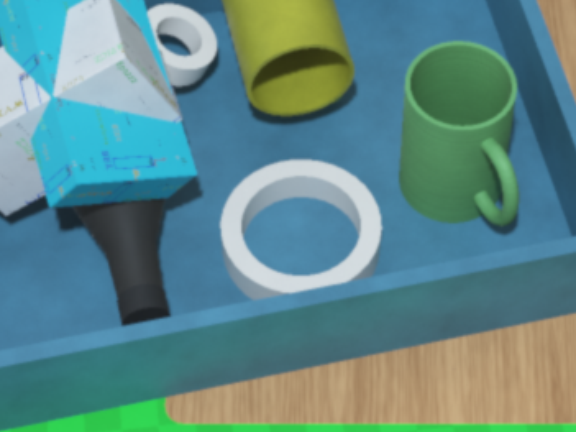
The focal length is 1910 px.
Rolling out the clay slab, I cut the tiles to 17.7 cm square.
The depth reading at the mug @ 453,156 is 117.5 cm.
